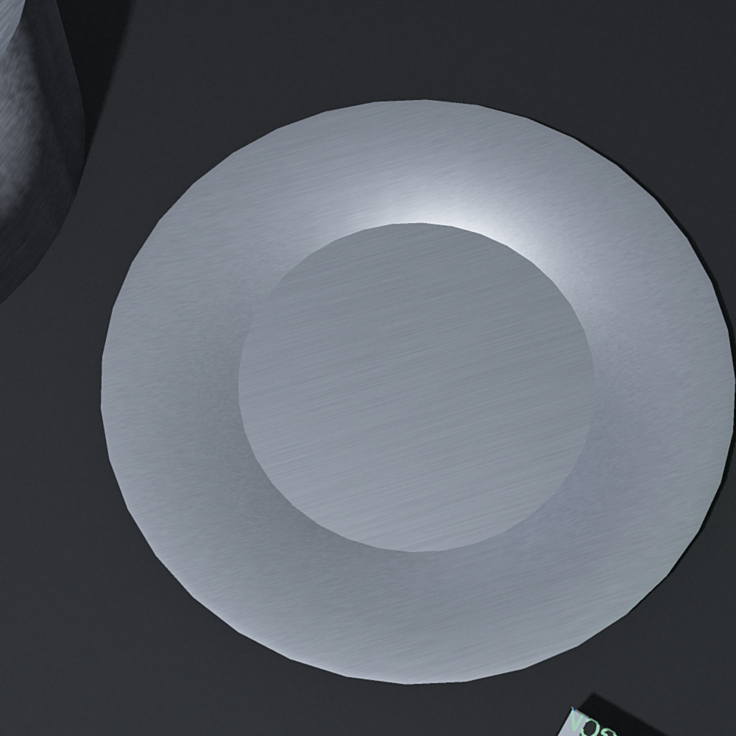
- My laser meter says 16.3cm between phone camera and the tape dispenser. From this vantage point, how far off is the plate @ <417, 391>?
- It's 57.7cm away.
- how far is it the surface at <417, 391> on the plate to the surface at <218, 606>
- About 10.7cm apart.
